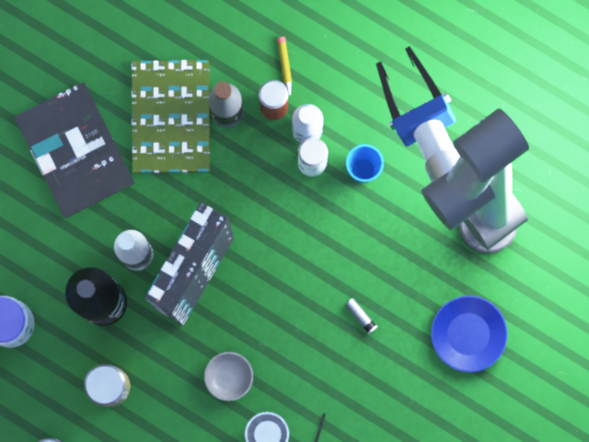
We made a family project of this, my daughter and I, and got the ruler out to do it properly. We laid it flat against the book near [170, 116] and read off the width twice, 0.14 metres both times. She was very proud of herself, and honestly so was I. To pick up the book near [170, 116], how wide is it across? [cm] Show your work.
Real span ≈ 14.0 cm (your figure)
Answer: 14.0 cm
